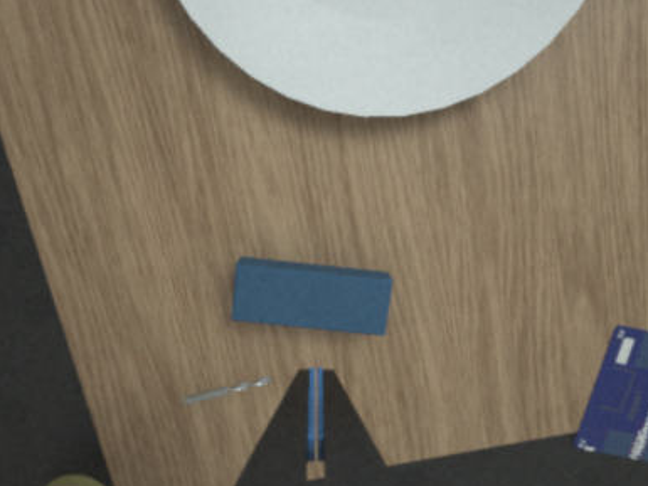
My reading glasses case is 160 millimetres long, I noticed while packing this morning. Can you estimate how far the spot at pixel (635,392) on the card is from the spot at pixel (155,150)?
approx 329 millimetres
